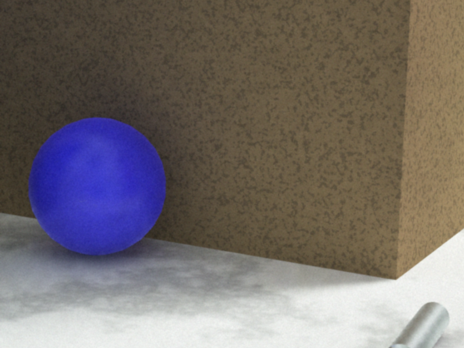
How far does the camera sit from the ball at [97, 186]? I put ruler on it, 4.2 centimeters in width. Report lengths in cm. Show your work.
True size = 4.2 cm (given)
Edge pixels: (28, 186), (165, 186)
Size in pixels = 165 - 28 = 137 px
Focal length: about 1530 px
Depth = focal length * true size / size in pixels = 1530 * 4.2 / 137 = 46.9 cm
